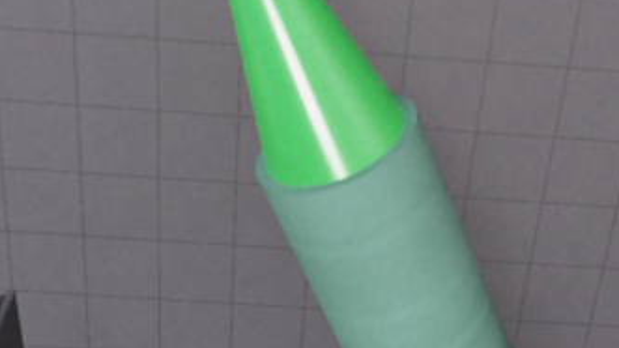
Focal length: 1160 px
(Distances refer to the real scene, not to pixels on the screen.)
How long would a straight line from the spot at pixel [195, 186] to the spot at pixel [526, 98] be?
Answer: 0.04 meters
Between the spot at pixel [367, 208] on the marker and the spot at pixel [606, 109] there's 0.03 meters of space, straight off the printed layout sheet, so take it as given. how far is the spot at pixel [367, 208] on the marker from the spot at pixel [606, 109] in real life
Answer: 0.03 meters
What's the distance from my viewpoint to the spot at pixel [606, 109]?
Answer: 0.12 meters
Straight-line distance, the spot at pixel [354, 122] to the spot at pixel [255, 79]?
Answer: 0.01 meters
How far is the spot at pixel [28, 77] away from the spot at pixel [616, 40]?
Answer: 0.06 meters
